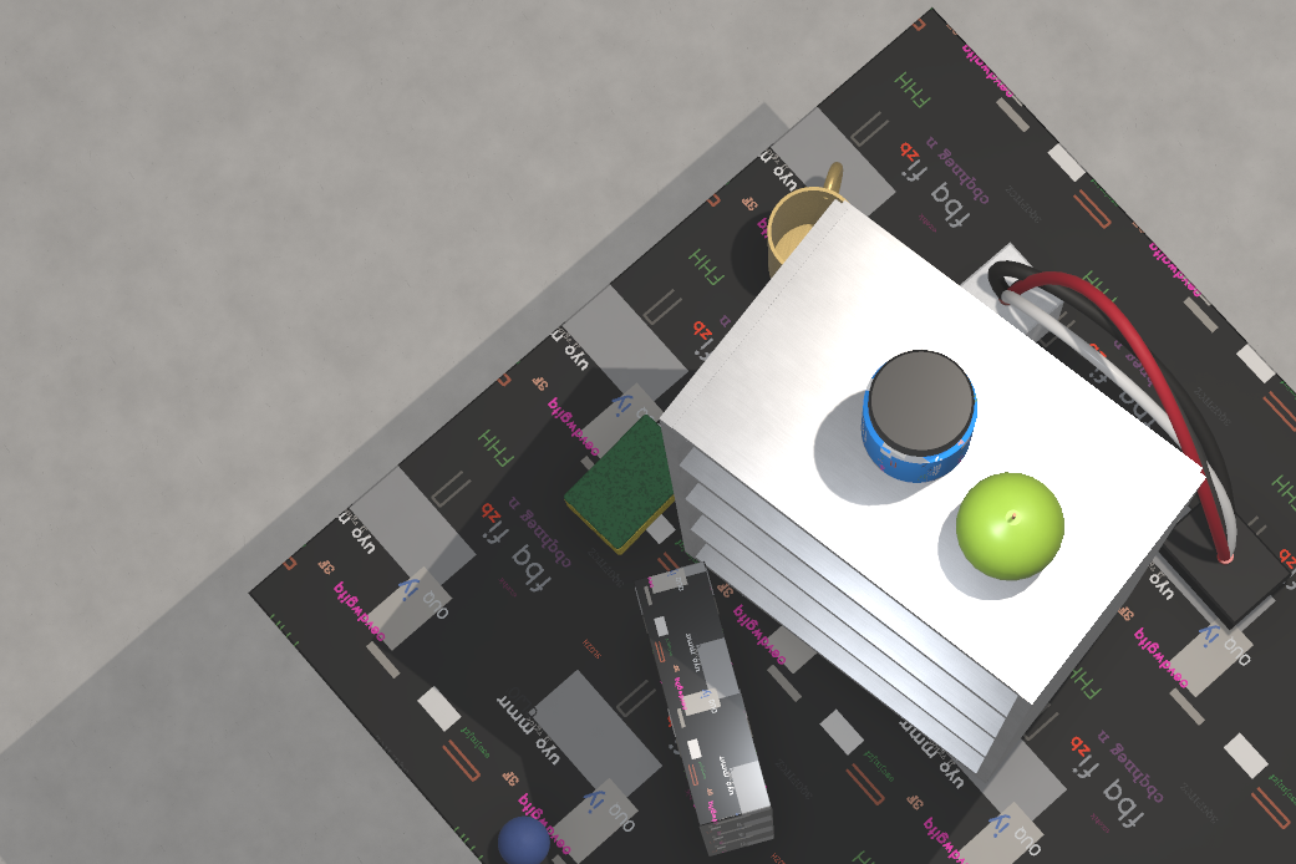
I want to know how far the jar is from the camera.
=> About 2.19 metres.
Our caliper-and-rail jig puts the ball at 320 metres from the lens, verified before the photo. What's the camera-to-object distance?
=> Roughly 2.74 metres. The 320 metres figure must have the wrong number or unit.
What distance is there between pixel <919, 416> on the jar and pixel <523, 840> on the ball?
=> About 0.71 metres.
